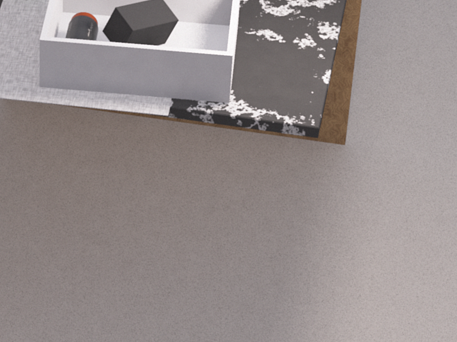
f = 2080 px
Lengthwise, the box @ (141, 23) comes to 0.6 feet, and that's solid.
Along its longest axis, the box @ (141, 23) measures 0.6 feet.
